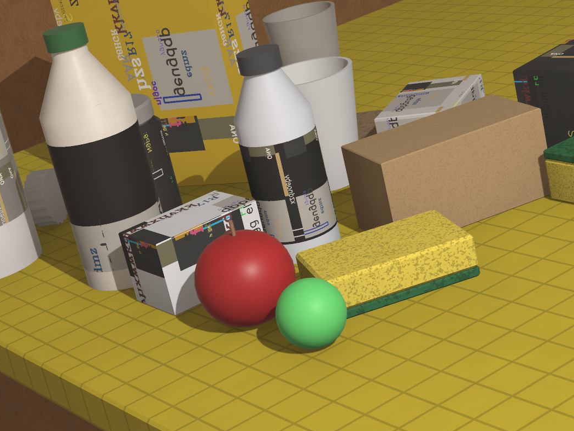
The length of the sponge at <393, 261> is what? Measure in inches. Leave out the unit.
3.8

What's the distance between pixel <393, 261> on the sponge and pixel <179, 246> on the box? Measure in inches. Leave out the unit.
6

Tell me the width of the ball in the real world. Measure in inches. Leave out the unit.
1.7

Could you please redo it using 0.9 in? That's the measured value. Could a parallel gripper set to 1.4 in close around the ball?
Yes

